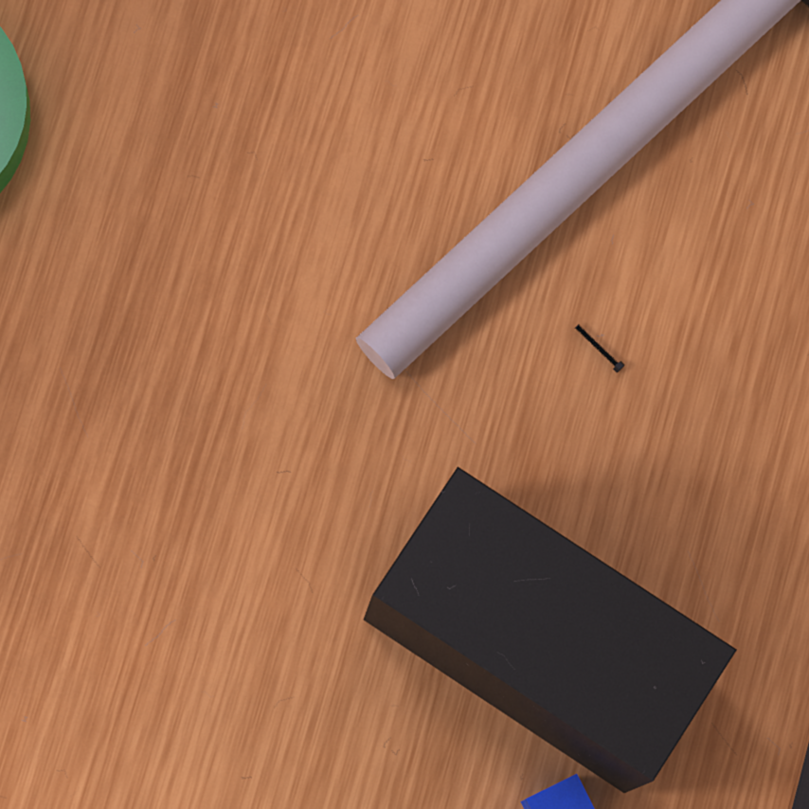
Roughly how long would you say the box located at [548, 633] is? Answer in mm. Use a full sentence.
The longest visible dimension of the box located at [548, 633] is 135 mm.
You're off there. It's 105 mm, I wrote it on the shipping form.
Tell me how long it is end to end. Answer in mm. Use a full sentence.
Along its longest axis, the box located at [548, 633] measures 105 mm.
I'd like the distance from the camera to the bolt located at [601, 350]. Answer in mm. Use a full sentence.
The bolt located at [601, 350] is at a depth of 966 mm.
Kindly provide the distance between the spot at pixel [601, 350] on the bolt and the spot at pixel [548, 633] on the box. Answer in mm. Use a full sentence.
The spot at pixel [601, 350] on the bolt and the spot at pixel [548, 633] on the box are 128 mm apart.
